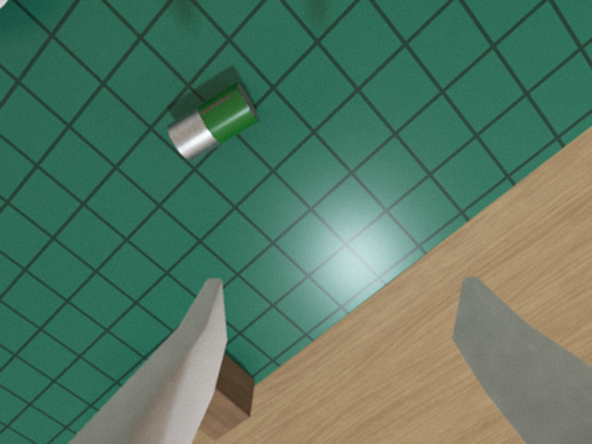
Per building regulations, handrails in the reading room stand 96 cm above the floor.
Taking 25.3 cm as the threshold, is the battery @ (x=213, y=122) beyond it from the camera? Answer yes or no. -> No.
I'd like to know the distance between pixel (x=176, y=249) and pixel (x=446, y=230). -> 19.7 cm.
